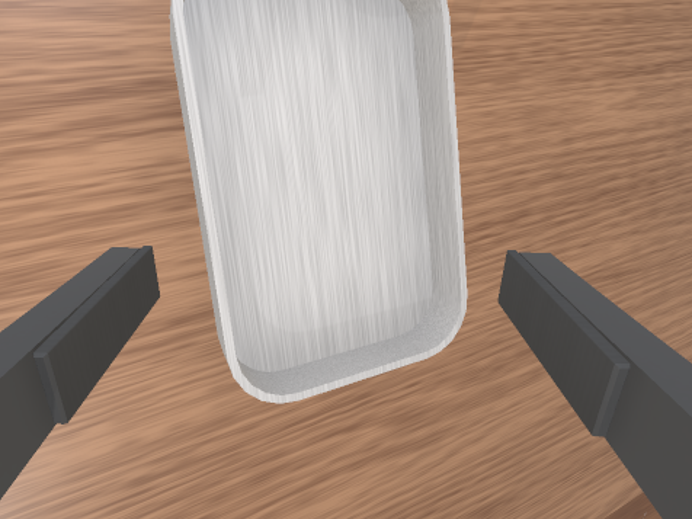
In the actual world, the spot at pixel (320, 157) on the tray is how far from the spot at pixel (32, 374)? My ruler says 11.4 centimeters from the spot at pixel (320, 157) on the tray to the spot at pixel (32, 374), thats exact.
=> 11.4 centimeters
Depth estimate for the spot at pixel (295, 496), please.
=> Roughly 16.5 centimeters
